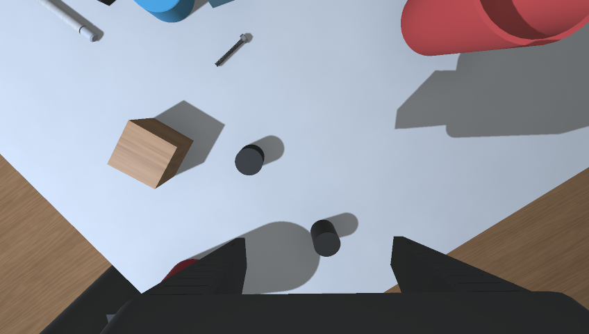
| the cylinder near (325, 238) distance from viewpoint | 23 cm |
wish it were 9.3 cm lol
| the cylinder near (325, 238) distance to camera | 23 cm |
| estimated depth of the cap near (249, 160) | 21.4 cm |
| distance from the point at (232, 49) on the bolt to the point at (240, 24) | 2.2 cm |
